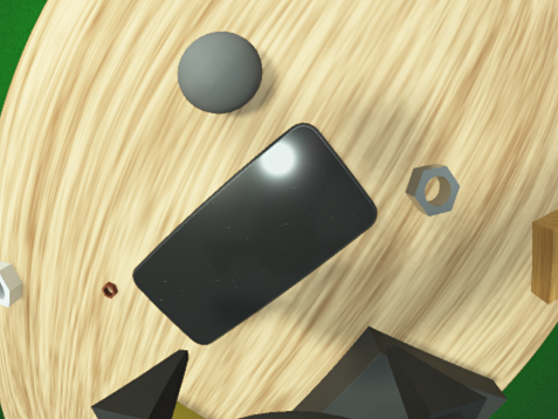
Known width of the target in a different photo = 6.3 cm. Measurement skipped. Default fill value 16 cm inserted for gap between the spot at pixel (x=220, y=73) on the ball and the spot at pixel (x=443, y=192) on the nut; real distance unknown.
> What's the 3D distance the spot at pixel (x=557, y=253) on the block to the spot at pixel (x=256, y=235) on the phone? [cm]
~20.3 cm
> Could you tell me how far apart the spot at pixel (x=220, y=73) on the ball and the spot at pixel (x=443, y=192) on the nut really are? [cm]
~13.3 cm
